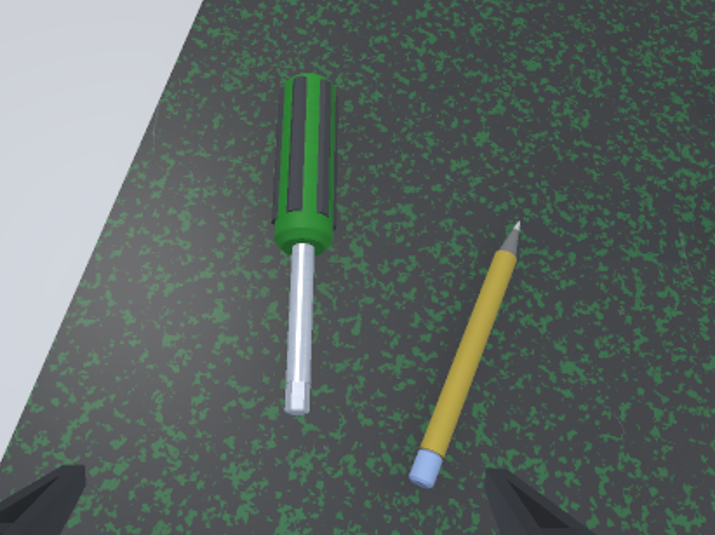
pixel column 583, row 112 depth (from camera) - 0.314 meters
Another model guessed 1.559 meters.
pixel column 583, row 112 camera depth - 0.314 meters
